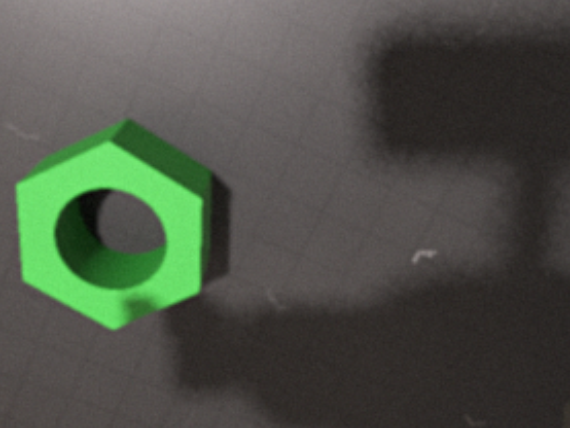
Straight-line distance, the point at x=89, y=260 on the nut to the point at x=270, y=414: 6.6 centimeters.
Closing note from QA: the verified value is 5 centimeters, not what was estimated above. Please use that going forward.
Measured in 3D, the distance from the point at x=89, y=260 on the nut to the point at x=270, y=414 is 5 centimeters.
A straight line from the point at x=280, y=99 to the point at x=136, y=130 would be 2.5 centimeters long.
